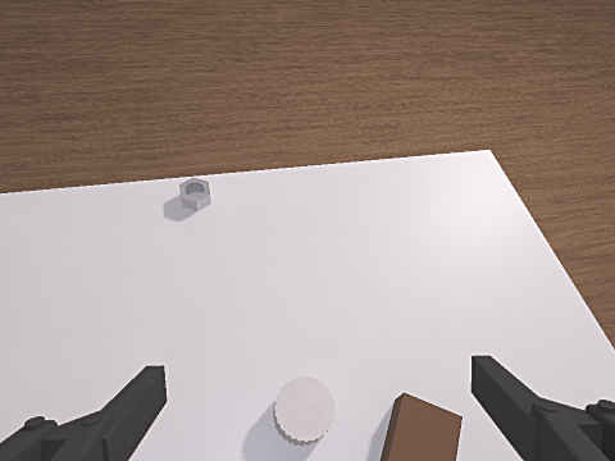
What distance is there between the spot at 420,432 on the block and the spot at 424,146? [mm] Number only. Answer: 1408
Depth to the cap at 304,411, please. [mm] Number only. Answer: 211
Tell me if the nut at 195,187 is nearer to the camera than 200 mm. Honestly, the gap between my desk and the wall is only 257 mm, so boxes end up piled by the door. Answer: no
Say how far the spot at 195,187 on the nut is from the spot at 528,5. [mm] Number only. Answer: 2545
